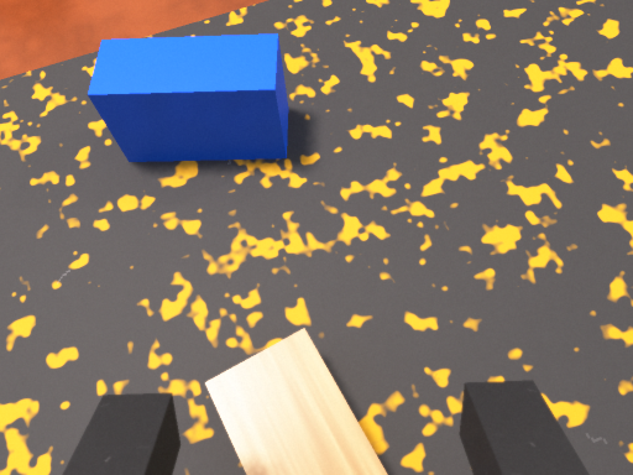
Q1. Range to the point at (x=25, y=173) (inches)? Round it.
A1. 8 inches

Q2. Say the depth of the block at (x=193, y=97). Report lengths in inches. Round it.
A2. 7 inches

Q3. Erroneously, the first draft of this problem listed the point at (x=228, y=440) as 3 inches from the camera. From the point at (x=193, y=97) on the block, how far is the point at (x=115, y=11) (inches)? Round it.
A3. 4 inches

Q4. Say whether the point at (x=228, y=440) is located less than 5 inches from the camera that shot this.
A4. no

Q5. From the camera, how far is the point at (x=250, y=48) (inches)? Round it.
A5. 7 inches

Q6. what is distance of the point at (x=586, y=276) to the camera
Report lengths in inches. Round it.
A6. 7 inches

